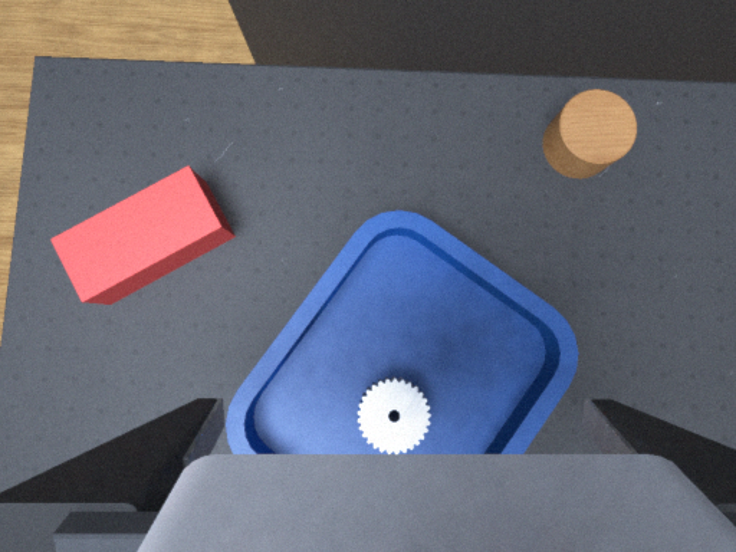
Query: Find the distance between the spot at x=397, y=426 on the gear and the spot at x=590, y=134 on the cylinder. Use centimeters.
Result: Roughly 14.8 cm.
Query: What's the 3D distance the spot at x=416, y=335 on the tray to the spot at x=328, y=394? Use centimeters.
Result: My estimate is 4.7 cm.
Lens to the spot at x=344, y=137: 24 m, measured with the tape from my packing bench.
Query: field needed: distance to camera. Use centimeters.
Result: About 23.7 cm, going by the photo. Is 24 m a typo?
